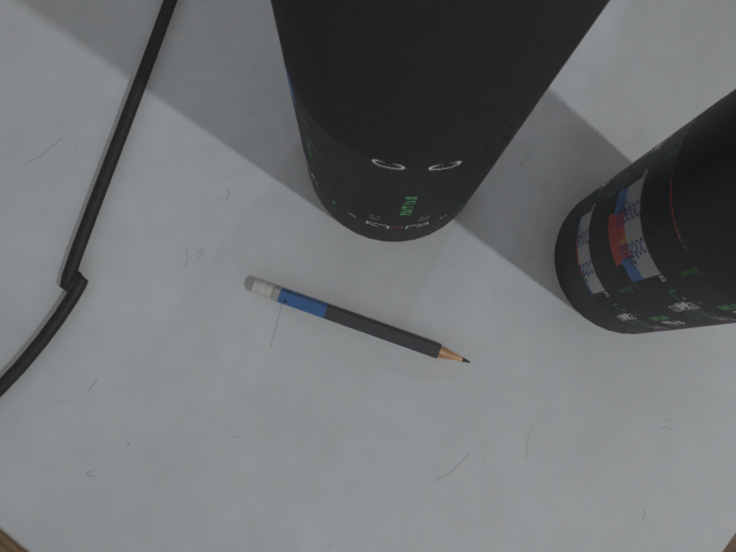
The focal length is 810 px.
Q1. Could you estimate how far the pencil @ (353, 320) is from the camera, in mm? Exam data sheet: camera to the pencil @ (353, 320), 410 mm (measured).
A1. 410 millimeters.

